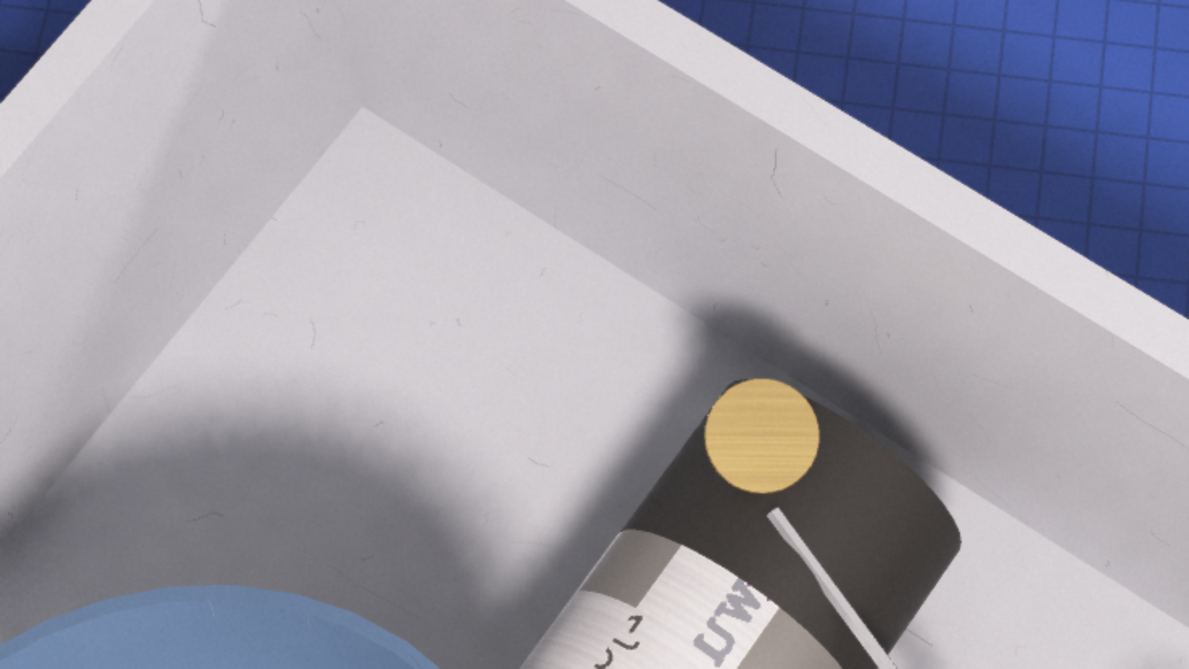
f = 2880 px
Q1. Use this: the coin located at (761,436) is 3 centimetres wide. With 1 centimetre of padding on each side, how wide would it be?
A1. Going by the figure you gave, it's 5 centimetres.

